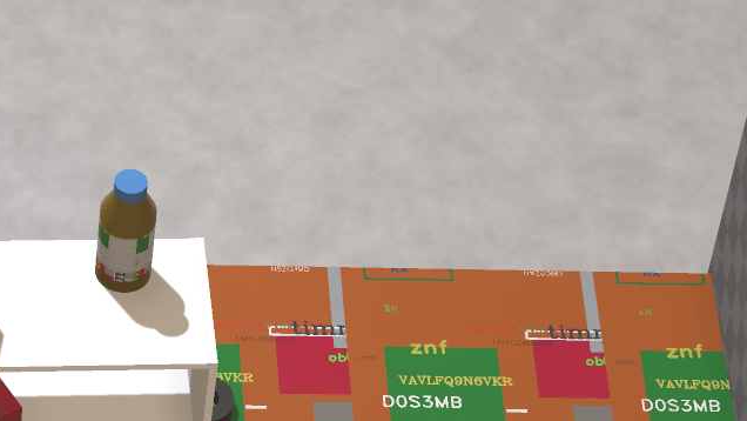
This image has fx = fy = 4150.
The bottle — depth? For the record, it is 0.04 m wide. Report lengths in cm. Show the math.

Physical span ≈ 4.0 cm (your figure)
Edge pixels: (99, 228), (154, 233)
Span in pixels = sqrt((154 - 99)^2 + (233 - 228)^2) = 55 px
Depth = focal length * physical span / span in pixels = 4150 * 4.0 / 55 = 301.8 cm
